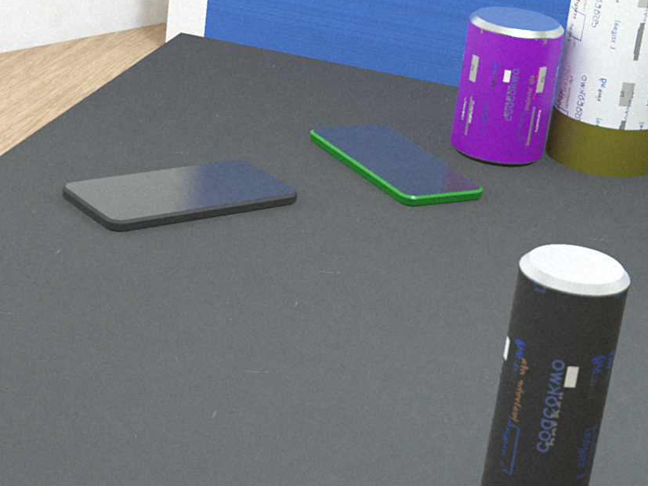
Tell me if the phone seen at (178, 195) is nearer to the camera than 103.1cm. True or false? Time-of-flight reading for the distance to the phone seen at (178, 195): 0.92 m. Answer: true
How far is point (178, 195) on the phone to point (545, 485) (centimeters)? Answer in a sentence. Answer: Taking depth into account, point (178, 195) on the phone and point (545, 485) are 33.5cm apart.
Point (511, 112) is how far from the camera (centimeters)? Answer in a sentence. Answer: Along the camera's viewing axis, point (511, 112) is 102.7cm out.
